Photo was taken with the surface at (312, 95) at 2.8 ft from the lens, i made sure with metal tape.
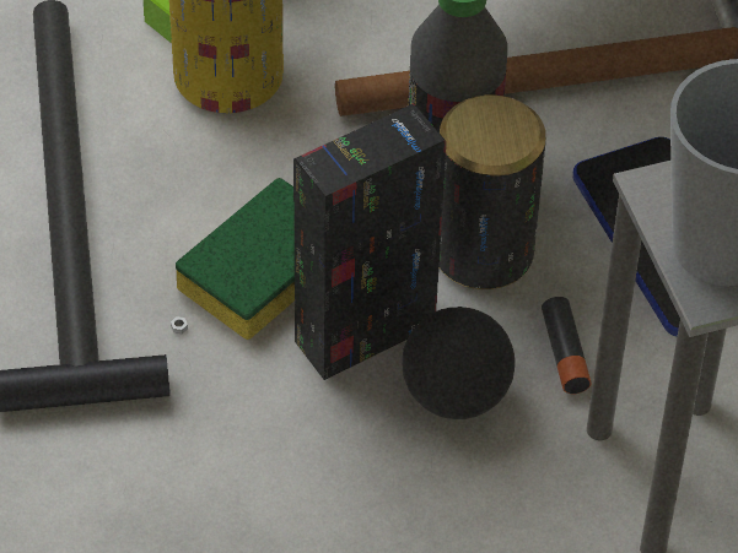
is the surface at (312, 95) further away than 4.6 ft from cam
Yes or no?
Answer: no
